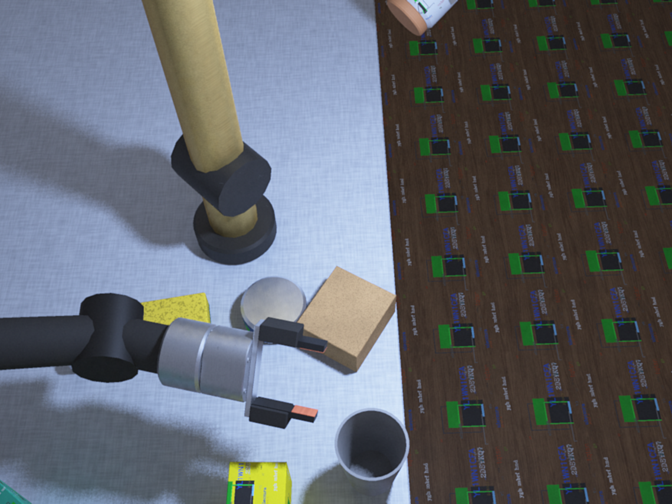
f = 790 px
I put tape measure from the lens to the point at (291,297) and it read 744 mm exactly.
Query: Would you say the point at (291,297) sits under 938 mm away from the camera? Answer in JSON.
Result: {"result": true}
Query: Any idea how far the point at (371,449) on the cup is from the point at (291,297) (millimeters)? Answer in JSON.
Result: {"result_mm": 160}
